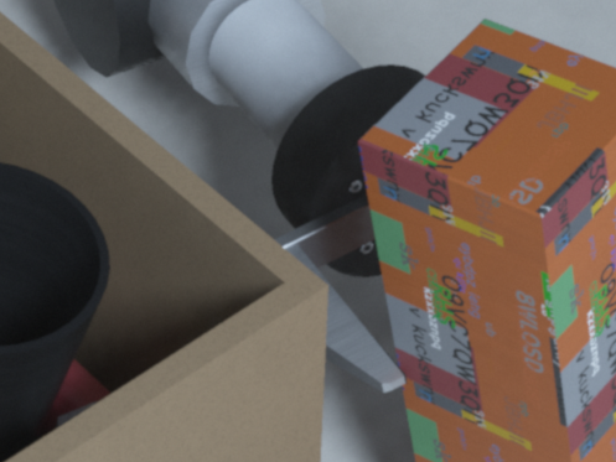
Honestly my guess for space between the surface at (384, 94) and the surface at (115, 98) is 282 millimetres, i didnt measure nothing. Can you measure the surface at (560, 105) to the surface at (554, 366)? Approximately 81 millimetres.
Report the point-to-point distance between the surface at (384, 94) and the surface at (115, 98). Approximately 220 millimetres.
